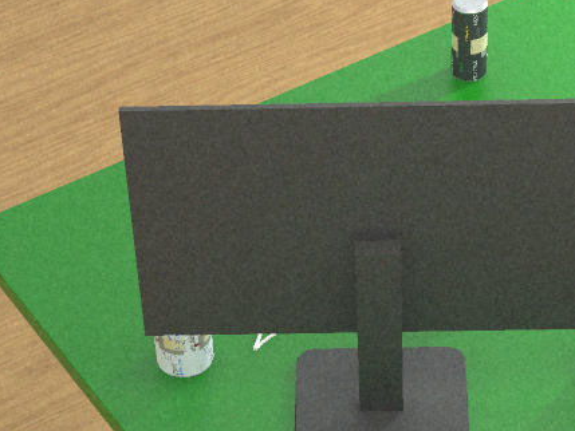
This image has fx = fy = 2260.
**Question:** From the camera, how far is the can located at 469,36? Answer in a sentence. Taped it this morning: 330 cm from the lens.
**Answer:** In camera coordinates, the can located at 469,36 has a depth of 330 cm.

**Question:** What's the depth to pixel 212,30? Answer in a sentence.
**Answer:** In camera coordinates, pixel 212,30 has a depth of 473 cm.

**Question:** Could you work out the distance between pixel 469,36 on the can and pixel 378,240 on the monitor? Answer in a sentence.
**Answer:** A string stretched from pixel 469,36 on the can to pixel 378,240 on the monitor would measure 69 cm.

